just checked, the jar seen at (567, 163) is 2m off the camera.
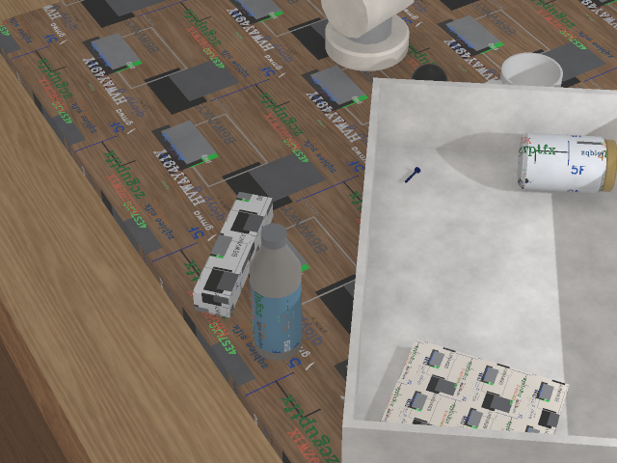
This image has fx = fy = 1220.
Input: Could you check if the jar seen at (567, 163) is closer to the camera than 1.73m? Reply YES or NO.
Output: NO.
